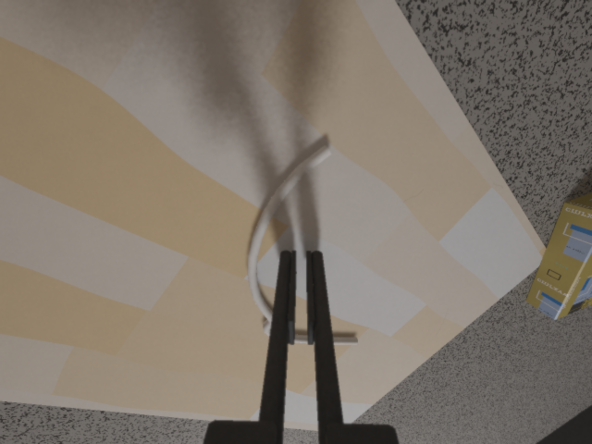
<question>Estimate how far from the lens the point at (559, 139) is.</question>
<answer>124mm.</answer>
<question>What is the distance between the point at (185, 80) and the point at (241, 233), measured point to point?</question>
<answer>63mm.</answer>
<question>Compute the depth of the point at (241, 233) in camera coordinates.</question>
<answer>104mm.</answer>
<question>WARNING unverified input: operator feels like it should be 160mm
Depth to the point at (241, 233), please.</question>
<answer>104mm.</answer>
